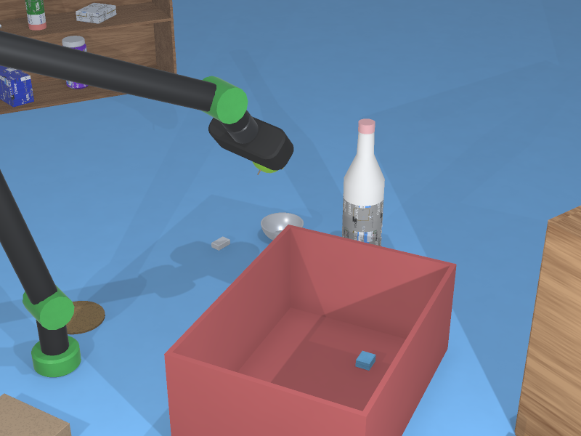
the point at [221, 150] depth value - 2.24 meters
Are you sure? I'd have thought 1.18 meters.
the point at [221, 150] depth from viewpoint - 2.24 meters
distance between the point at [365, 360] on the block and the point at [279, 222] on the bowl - 0.48 meters
